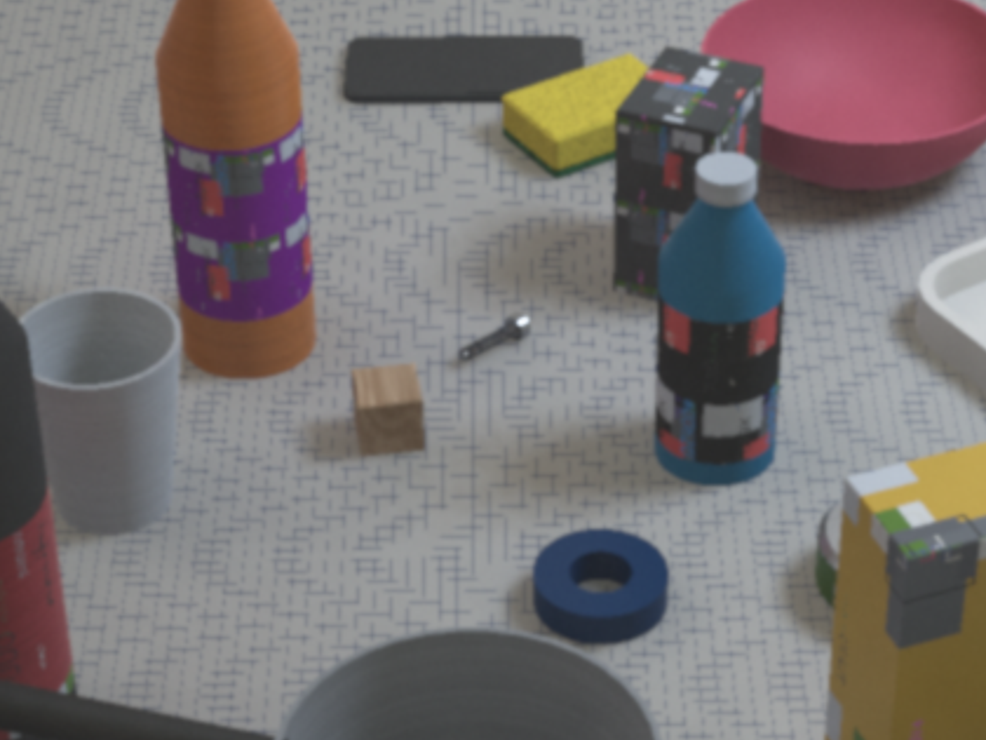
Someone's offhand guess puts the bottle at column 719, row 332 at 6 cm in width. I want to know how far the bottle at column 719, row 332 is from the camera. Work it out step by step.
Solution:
Physical span ≈ 6.4 cm
Endpoints: (659, 317), (783, 321)
Apparent span = sqrt((783 - 659)^2 + (321 - 317)^2) = 124 px
Focal length ≈ 2960 px
Distance from the camera = focal length * physical span / apparent span = 2960 * 6.4 / 124 = 152.8 cm
